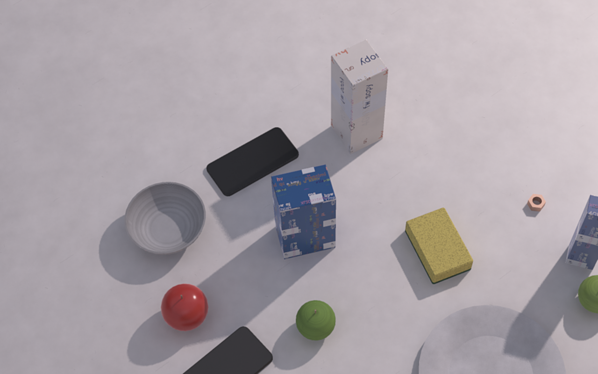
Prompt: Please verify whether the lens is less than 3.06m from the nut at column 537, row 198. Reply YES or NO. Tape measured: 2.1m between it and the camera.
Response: YES

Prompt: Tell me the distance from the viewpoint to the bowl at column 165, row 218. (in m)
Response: Approximately 2.1m

